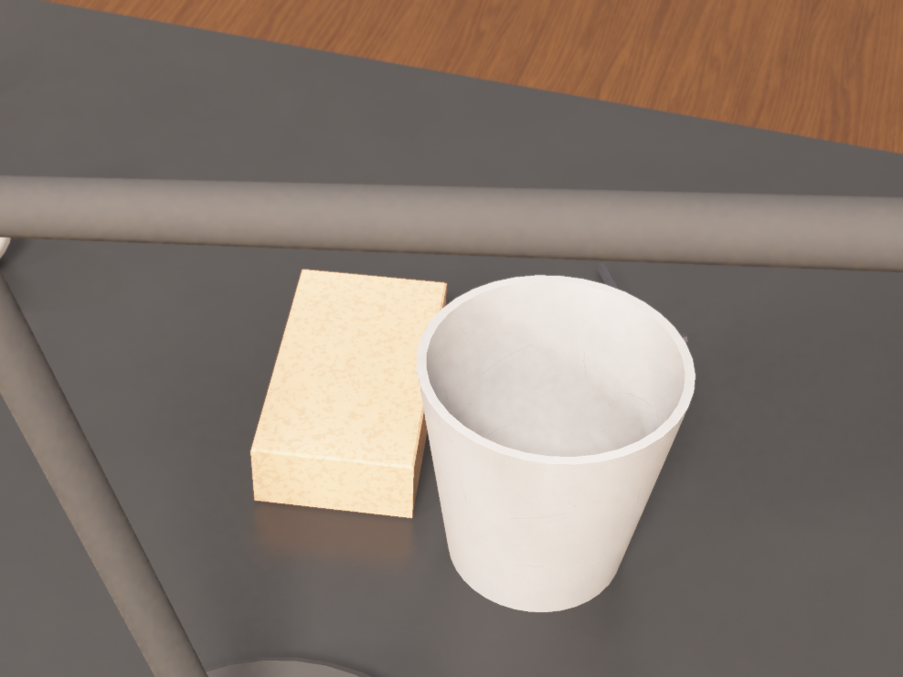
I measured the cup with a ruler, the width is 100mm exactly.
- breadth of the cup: 100mm.
